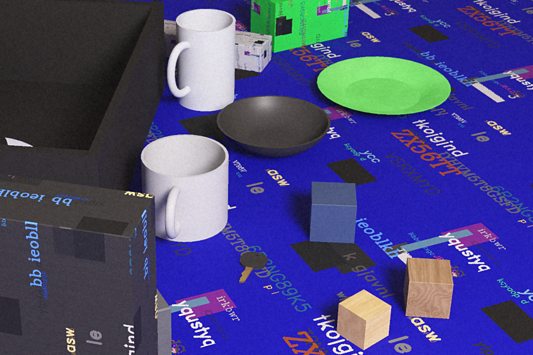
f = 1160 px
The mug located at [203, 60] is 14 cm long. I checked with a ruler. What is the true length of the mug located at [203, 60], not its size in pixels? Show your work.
Physical size = 14.0 cm (given)
No estimate is needed, so the answer is 14.0 cm.
